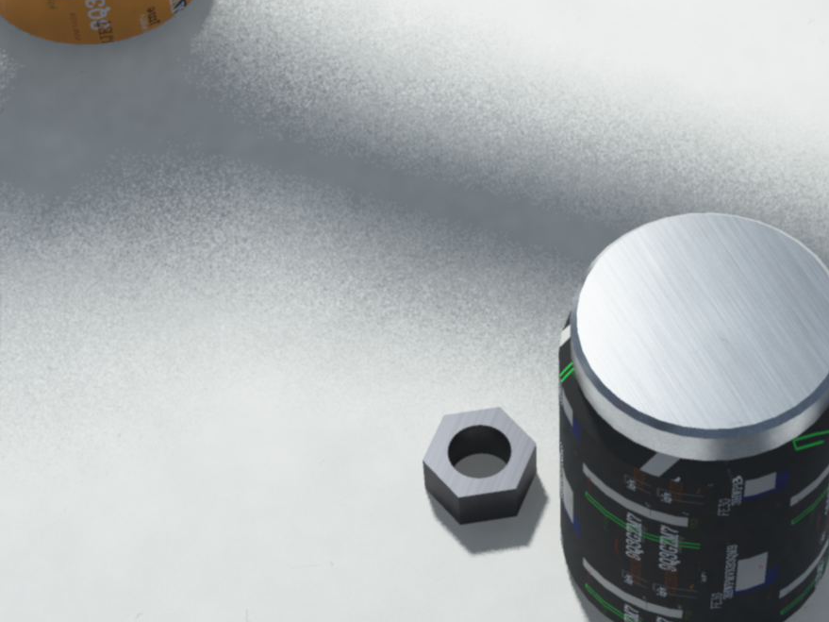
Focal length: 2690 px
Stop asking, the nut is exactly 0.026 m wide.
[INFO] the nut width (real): 0.026 m
